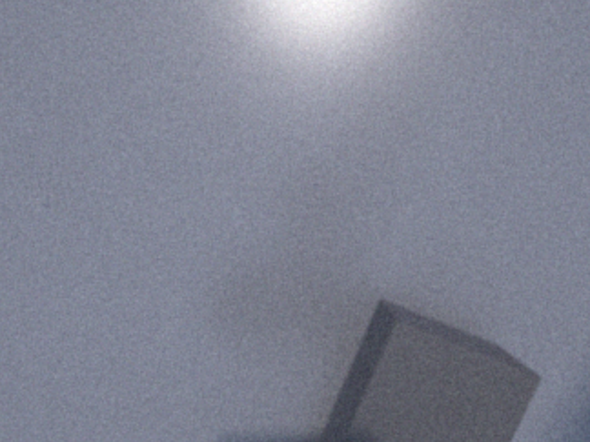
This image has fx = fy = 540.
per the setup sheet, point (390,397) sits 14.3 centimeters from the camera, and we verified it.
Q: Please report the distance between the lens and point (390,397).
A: 14.3 centimeters.
